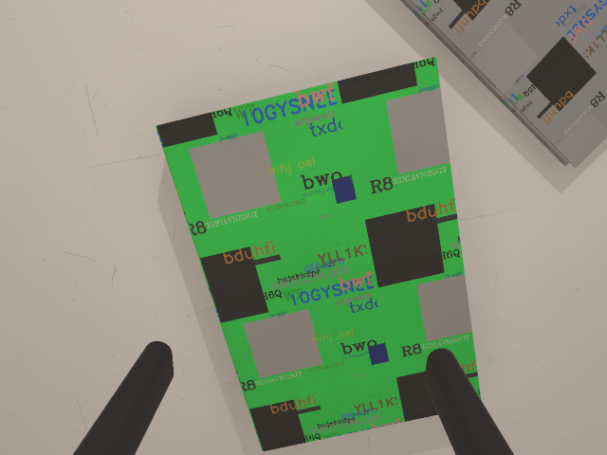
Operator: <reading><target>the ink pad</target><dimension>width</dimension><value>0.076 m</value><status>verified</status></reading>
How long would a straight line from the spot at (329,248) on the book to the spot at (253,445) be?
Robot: approximately 0.165 m
